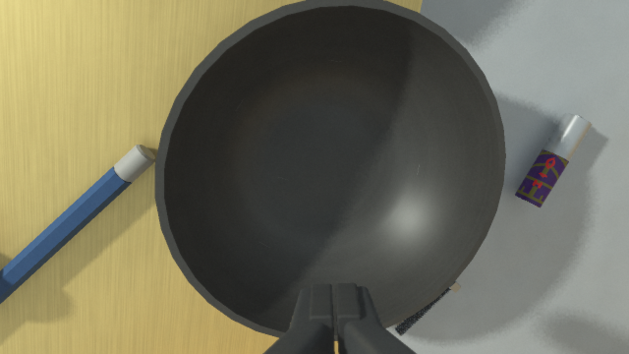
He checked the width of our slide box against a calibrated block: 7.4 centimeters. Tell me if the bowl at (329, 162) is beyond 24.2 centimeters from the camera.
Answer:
no
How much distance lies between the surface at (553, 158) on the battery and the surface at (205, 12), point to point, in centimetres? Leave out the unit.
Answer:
18.4
